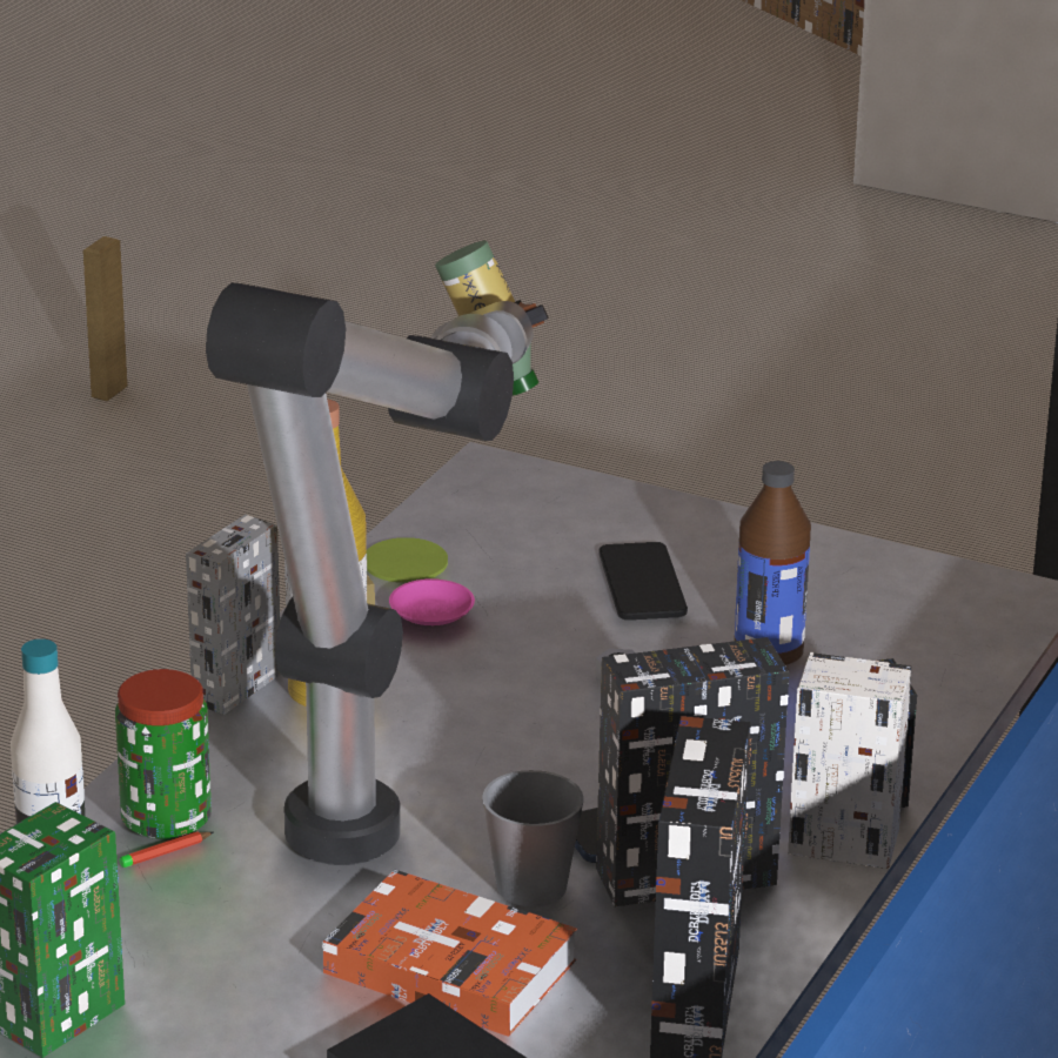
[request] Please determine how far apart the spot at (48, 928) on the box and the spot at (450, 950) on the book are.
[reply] 0.34 m.
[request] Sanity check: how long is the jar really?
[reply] 0.15 m.
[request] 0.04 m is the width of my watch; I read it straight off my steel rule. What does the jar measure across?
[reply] 0.08 m.
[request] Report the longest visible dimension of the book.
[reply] 0.18 m.
